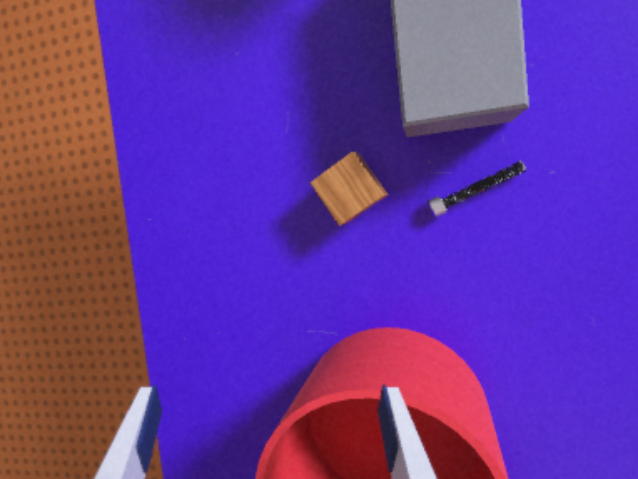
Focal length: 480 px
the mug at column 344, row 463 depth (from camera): 24.7 cm
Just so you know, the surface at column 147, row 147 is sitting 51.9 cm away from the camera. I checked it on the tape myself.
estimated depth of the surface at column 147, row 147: 51.9 cm
